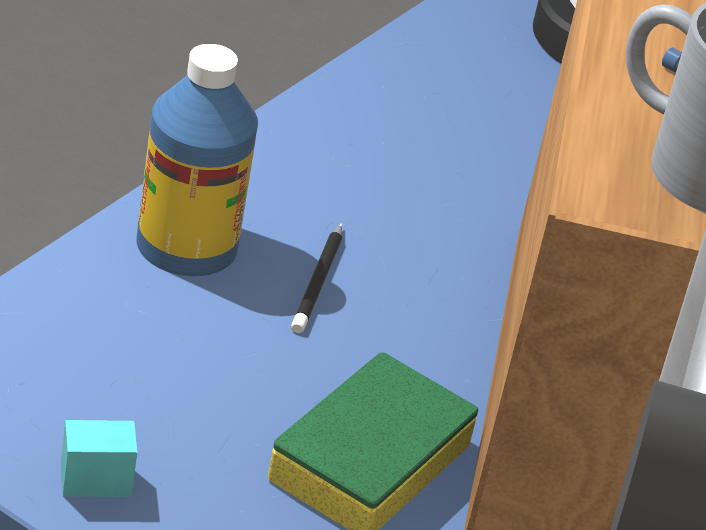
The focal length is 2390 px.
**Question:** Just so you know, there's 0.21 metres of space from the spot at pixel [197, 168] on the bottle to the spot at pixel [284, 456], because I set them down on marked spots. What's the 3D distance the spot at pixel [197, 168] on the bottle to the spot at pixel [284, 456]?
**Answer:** 0.21 metres

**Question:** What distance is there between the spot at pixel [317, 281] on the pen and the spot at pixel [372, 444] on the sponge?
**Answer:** 0.18 metres

